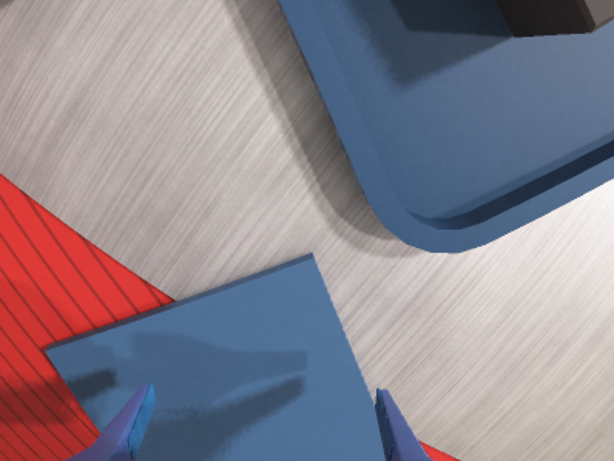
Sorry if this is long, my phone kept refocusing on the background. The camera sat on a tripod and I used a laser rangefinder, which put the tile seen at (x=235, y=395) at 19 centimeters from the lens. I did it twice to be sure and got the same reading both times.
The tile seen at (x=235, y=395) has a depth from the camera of 19 centimeters.
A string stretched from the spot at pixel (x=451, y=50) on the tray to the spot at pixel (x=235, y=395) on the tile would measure 15 centimeters.
